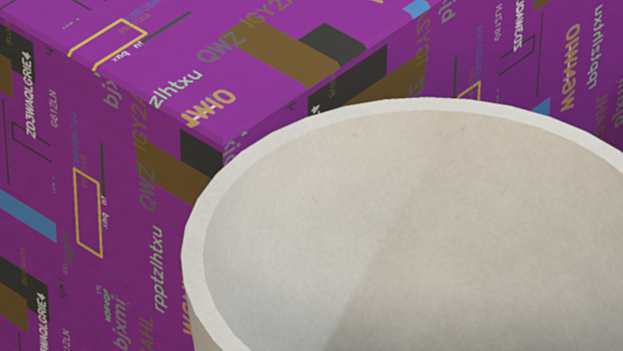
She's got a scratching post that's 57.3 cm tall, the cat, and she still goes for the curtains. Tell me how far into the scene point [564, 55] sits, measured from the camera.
~56.8 cm.
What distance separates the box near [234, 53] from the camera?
~51.4 cm.
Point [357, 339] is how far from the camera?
~48.7 cm.
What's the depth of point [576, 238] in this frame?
~46.8 cm.
